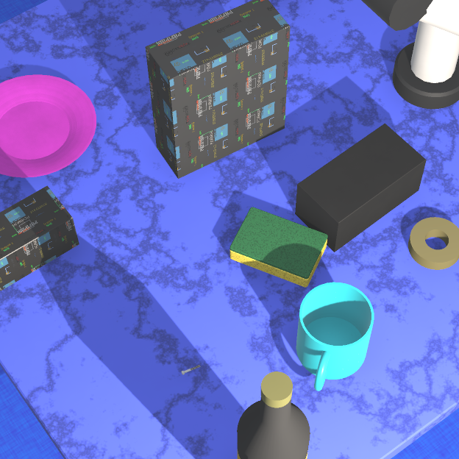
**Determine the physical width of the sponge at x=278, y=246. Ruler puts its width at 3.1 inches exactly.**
3.1 inches

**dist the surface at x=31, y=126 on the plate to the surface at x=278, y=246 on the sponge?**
About 16.5 inches

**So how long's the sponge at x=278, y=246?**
About 4.6 inches

